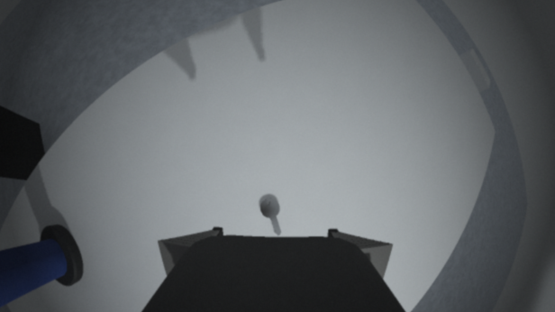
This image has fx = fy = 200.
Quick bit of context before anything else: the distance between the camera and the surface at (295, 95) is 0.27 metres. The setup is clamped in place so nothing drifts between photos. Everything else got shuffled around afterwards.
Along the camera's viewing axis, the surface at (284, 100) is 0.265 metres out.
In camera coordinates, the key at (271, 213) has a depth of 0.236 metres.
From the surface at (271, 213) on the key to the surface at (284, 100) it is 0.146 metres.
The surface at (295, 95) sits 0.27 metres from the camera.
